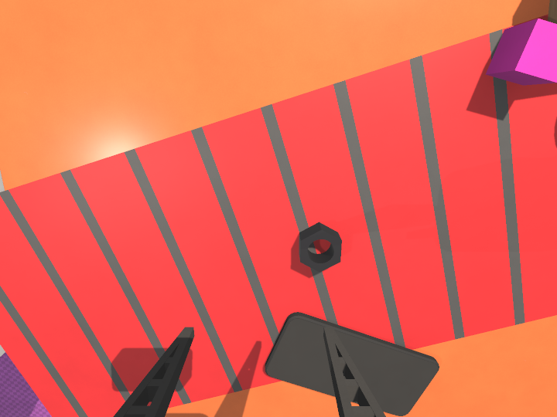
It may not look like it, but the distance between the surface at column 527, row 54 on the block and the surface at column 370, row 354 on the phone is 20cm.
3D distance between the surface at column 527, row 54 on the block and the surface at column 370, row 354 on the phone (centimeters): 20
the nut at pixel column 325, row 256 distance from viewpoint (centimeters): 20
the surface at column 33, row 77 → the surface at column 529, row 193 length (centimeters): 30
